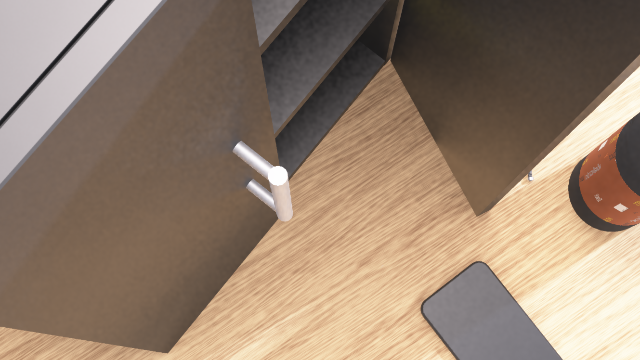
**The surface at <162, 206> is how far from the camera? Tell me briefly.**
I'd estimate 52.2 centimeters.

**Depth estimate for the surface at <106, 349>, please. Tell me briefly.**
It's roughly 90.7 centimeters from the lens.

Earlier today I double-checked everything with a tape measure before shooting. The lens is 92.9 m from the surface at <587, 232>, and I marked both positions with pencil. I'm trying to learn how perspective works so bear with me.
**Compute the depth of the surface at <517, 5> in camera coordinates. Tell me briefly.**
It's roughly 57.5 centimeters from the lens.

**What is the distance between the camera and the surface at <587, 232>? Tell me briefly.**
That 92.9 m doesn't fit this picture. I'd estimate 92.9 centimeters.

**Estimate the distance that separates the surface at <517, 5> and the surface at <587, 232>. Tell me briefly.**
Close to 40.5 centimeters.

